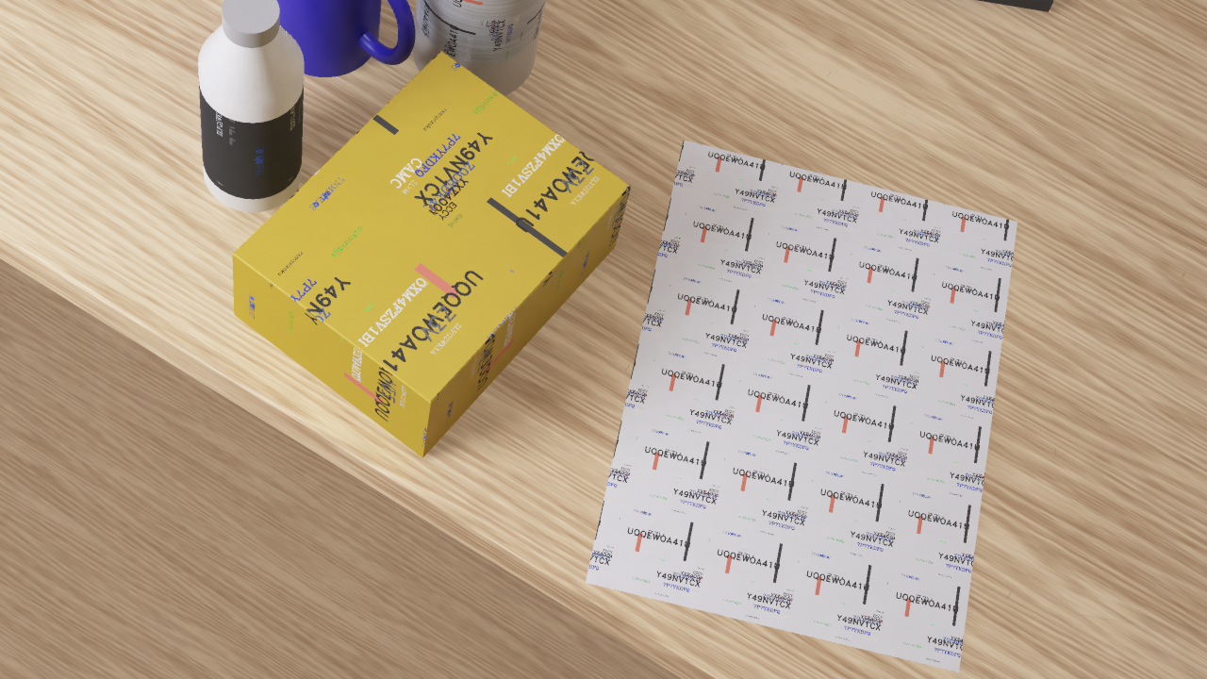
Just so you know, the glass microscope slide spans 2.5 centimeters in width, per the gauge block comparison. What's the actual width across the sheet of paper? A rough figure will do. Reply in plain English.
I'd say 21 centimeters.
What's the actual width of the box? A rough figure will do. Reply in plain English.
It measures about 19 centimeters.
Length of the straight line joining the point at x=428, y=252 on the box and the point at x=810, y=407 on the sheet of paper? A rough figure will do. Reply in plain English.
Close to 24 centimeters.
